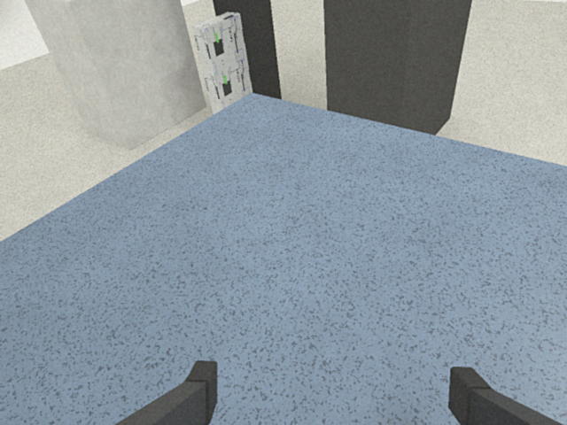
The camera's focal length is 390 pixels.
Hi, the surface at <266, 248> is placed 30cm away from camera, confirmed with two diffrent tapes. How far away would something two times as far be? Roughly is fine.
60cm

